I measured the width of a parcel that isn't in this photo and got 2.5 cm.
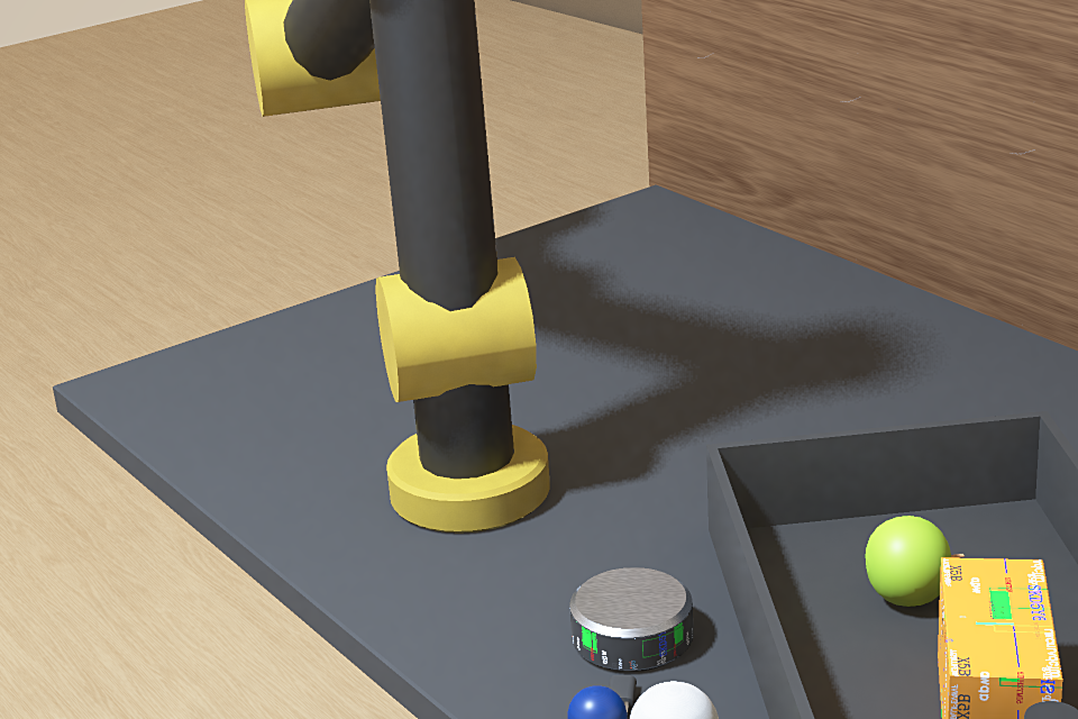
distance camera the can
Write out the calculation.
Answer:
Actual size ~ 8.3 cm
Edge pixels: (571, 622), (692, 617)
Size in the image = sqrt((692 - 571)**2 + (622 - 617)**2) = 121 px
Focal length ~ 1890 px
Depth = focal length * actual size / size in the image = 1890 * 8.3 / 121 = 129.6 cm
